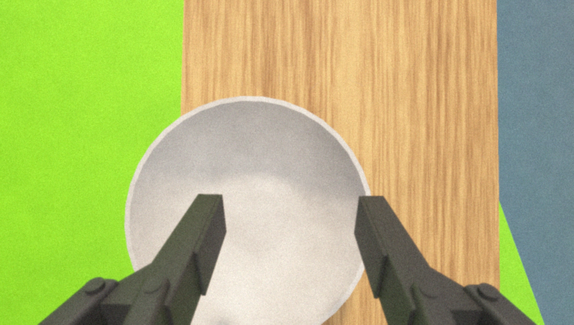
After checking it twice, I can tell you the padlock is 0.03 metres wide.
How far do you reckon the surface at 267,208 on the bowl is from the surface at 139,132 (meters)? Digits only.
0.119
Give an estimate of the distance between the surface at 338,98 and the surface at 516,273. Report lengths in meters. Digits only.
0.19
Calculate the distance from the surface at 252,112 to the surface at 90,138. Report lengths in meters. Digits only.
0.139
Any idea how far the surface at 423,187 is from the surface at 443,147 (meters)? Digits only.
0.035
